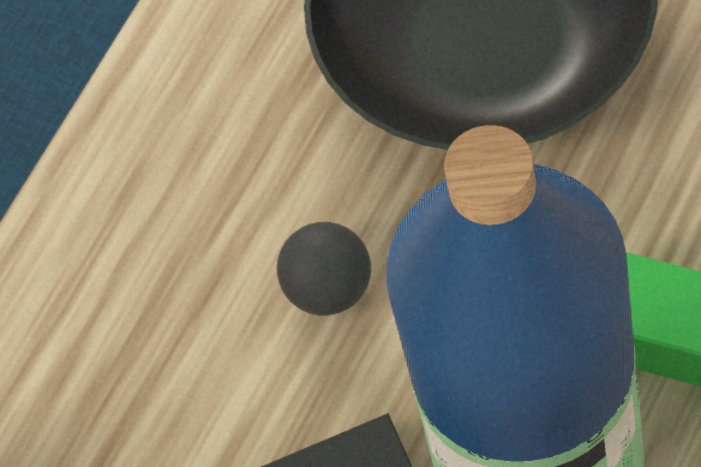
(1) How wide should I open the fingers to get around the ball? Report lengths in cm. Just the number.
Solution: 4.1
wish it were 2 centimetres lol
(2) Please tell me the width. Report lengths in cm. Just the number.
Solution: 4.1
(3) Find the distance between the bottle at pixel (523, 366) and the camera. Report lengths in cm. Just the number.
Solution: 94.4
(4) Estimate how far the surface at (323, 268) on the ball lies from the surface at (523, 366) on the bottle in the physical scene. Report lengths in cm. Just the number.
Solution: 26.3
